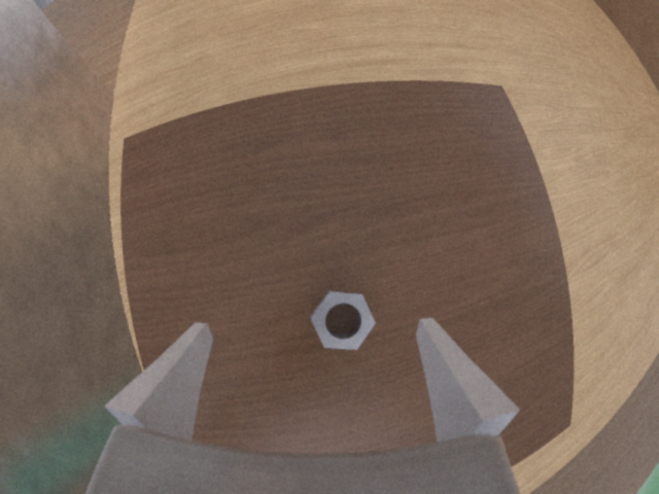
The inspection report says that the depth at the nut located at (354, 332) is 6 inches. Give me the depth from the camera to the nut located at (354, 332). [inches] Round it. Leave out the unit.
6

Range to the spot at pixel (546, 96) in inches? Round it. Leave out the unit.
8

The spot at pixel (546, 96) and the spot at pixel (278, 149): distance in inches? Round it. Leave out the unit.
12

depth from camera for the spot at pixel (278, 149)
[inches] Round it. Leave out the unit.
7

